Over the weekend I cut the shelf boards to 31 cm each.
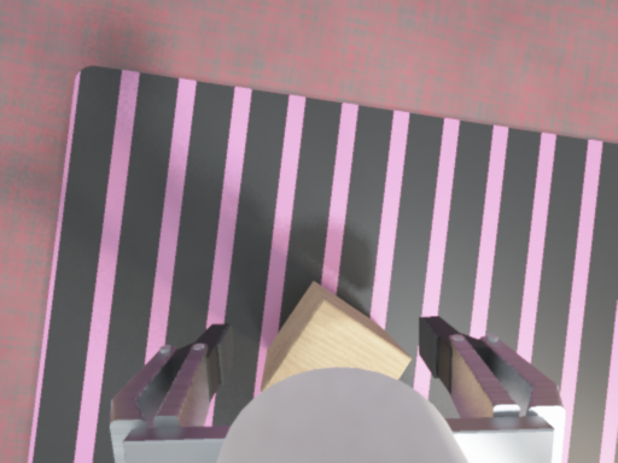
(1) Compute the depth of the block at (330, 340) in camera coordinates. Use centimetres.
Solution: 16.1cm
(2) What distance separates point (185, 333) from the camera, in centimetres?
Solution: 21.4cm
